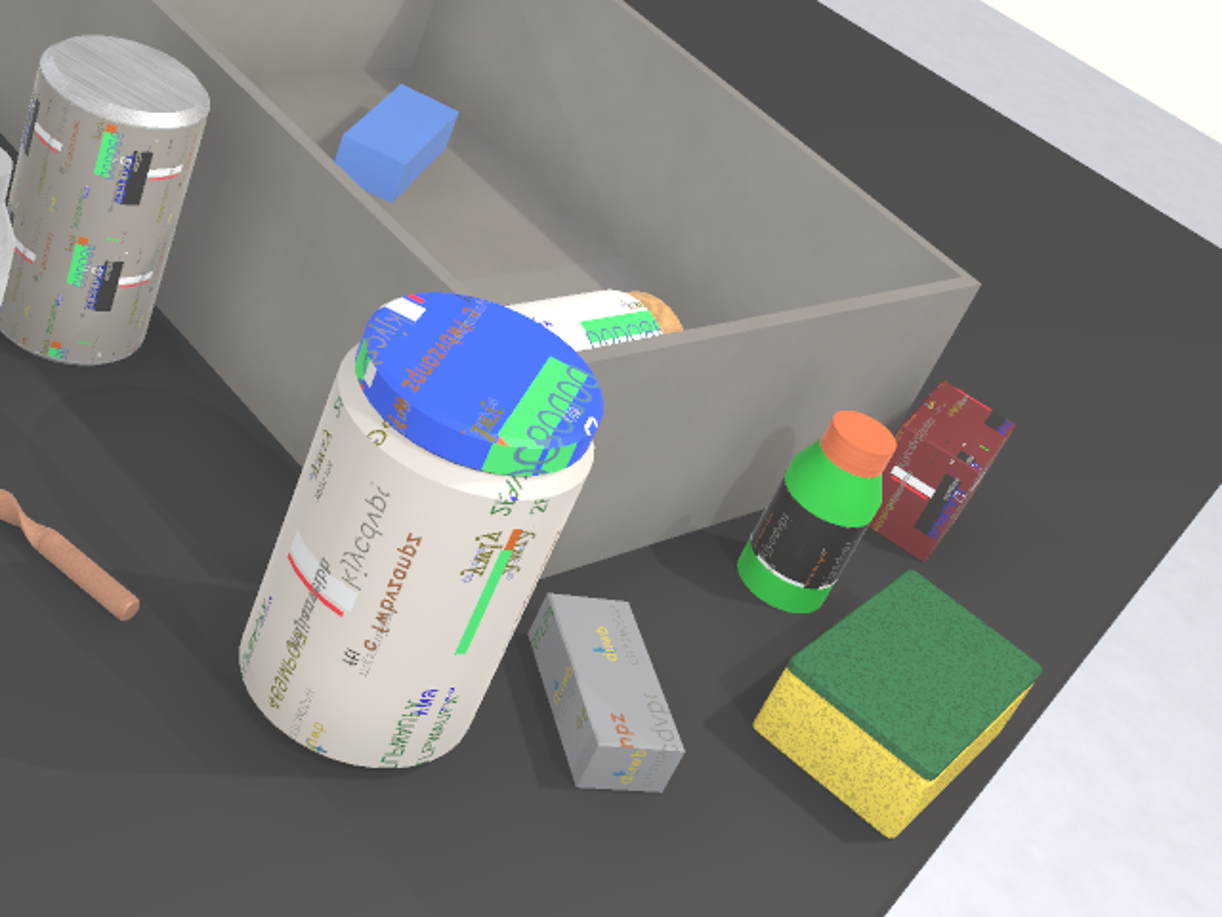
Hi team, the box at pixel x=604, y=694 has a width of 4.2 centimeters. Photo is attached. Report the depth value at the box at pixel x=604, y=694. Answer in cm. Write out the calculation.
Actual span = 4.2 cm (as stated)
Edge pixels: (553, 710), (656, 676)
Apparent span = √((656 − 553)² + (710 − 676)²) = 108 px
Focal length ≈ 1820 px
Depth = focal length × actual span / apparent span = 1820 × 4.2 / 108 = 70.8 cm
